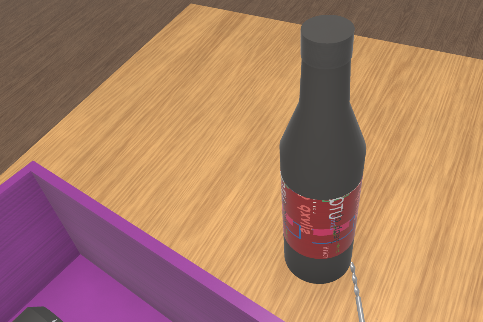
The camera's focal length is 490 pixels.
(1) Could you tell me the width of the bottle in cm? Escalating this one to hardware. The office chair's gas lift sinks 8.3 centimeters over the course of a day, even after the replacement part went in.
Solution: 5.8
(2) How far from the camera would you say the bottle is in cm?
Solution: 31.2
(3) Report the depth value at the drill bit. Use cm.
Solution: 40.5
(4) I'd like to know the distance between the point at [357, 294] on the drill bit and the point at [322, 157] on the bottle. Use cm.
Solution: 15.3
